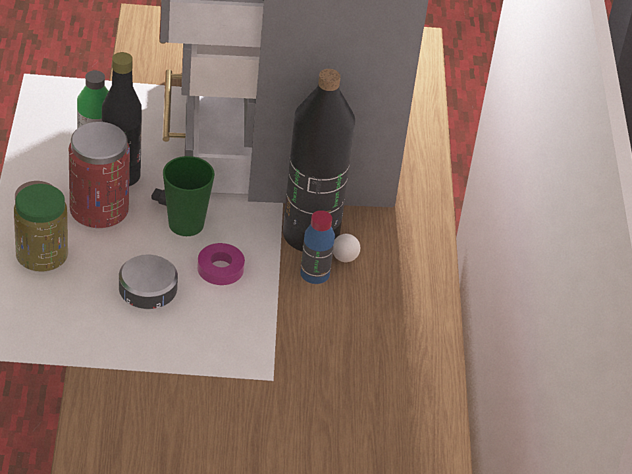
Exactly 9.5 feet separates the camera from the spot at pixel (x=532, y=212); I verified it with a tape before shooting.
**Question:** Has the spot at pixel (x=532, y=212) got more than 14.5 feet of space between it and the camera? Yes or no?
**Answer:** no

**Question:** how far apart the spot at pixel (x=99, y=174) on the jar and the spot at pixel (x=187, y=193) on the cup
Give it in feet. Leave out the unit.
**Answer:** 0.5

